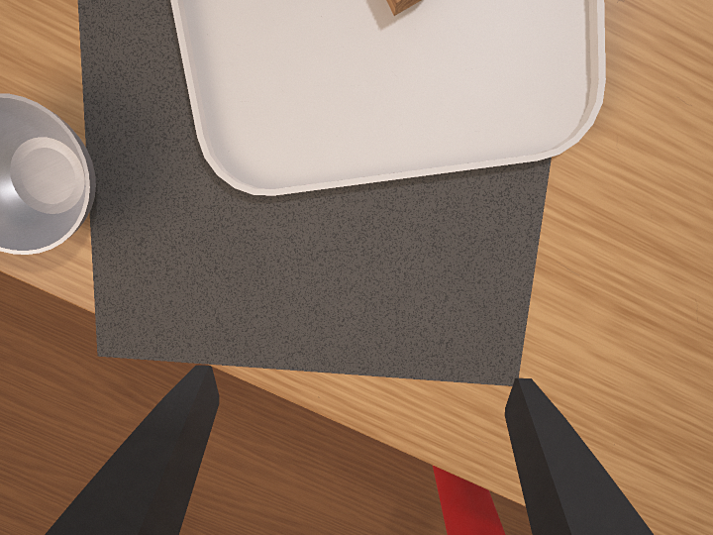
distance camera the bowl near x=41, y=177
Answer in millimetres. It's about 382 millimetres away.
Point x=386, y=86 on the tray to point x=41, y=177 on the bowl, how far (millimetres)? Approximately 295 millimetres.
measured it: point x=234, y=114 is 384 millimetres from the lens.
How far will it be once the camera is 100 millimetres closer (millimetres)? Going by the figure you gave, it's 284 millimetres.
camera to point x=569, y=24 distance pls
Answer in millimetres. The camera is 363 millimetres from point x=569, y=24.
